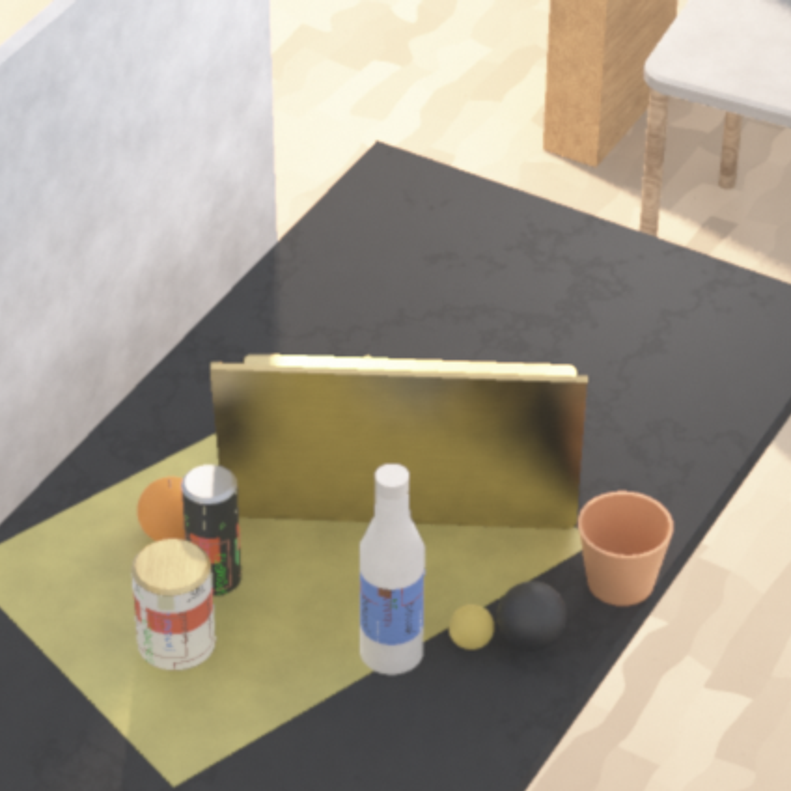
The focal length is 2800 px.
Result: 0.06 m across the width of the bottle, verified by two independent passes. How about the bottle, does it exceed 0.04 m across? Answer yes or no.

yes

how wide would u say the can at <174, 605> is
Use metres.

0.08 m

